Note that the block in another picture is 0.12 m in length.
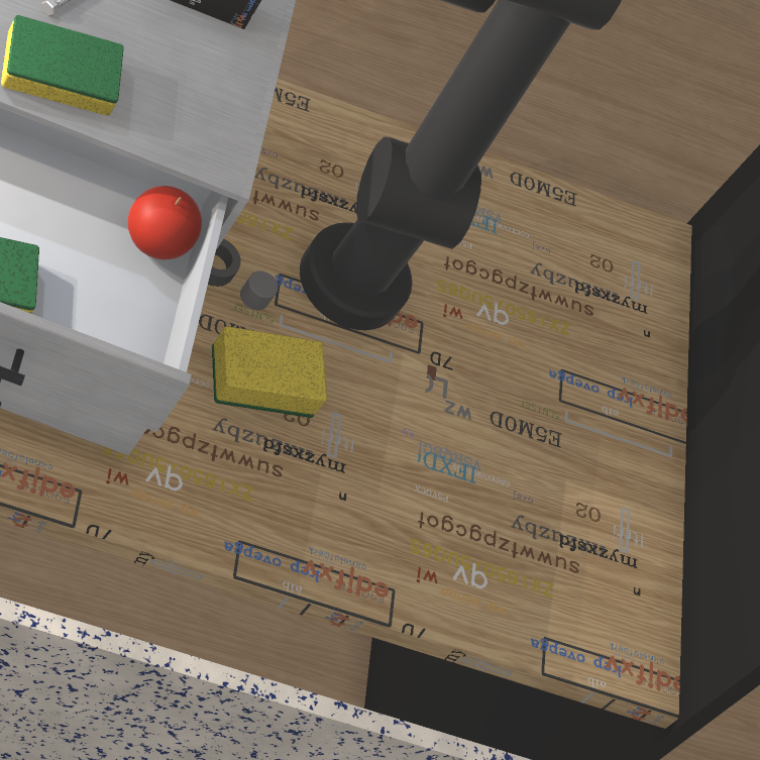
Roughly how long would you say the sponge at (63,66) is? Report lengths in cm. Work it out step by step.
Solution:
Depth ≈ 234.9 cm
Edges: (6, 49), (119, 81)
Apparent size = √((119 - 6)² + (81 - 49)²) = 117 px
Focal length ≈ 2430 px
True size = depth · apparent size / focal length = 234.9 · 117 / 2430 = 11.3 cm
